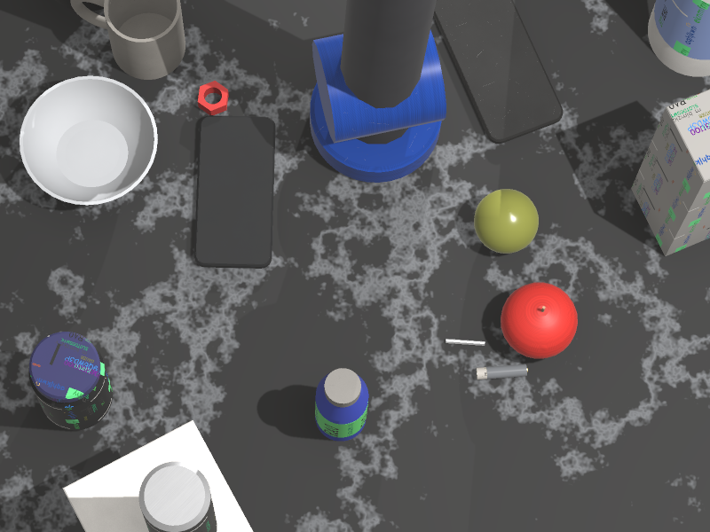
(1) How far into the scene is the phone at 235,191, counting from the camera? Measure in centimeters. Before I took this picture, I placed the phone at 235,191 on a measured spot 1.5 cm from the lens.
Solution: 1.5 cm can't be right. It looks like about 197 cm.
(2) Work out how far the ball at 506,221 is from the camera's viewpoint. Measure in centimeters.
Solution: Somewhere near 192 cm.
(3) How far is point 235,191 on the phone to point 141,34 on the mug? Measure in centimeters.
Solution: Somewhere around 18 cm.
